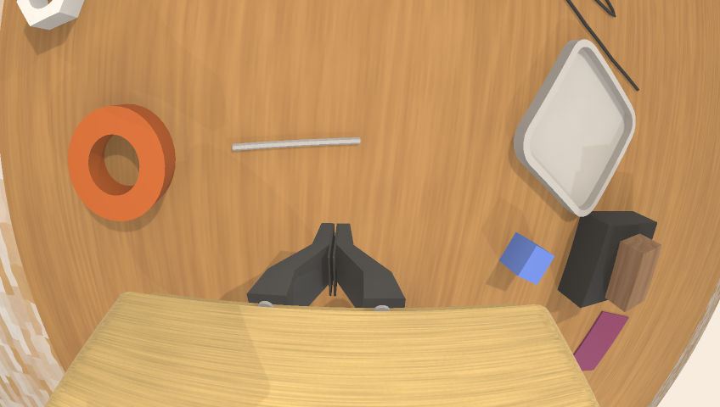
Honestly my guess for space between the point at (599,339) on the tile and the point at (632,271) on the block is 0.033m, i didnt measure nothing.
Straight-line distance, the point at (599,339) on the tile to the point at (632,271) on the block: 0.174m.
